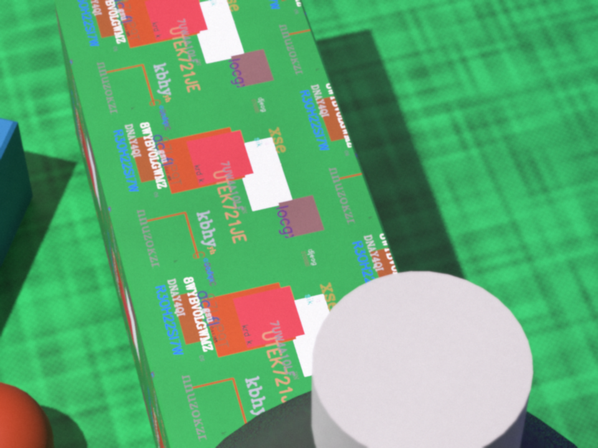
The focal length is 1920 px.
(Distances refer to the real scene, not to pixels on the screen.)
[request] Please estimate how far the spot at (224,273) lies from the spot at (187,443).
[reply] Roughly 0.057 m.
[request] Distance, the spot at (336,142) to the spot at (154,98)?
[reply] Roughly 0.059 m.
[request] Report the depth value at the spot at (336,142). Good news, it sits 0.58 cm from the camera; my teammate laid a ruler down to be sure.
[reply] I think there's been a mix-up: it looks like 0.584 m, not 0.58 cm.
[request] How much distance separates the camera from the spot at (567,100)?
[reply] Roughly 0.685 m.
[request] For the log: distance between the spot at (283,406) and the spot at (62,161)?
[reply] Roughly 0.361 m.
